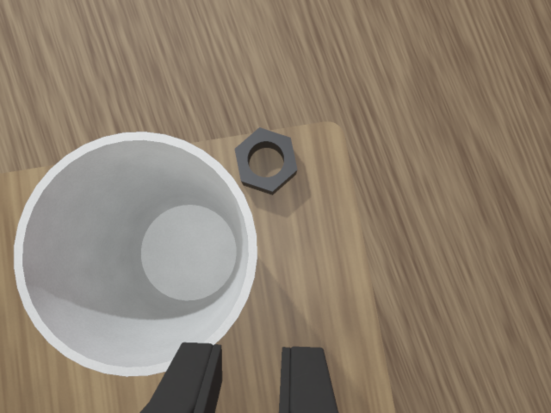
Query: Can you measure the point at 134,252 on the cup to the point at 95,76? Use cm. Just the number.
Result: 11.1
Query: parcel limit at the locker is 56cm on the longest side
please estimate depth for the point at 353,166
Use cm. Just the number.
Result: 27.9
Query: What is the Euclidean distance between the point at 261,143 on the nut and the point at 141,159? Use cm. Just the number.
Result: 8.9
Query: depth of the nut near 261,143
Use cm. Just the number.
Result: 26.7
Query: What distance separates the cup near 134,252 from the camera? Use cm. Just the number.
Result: 26.1
